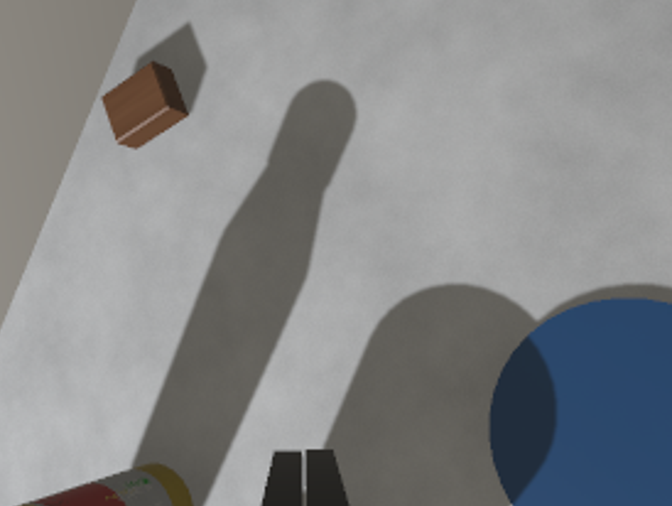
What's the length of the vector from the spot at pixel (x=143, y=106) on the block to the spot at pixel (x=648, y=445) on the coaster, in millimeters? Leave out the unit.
261
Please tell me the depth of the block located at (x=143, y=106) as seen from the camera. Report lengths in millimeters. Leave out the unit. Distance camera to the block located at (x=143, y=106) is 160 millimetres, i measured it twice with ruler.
160
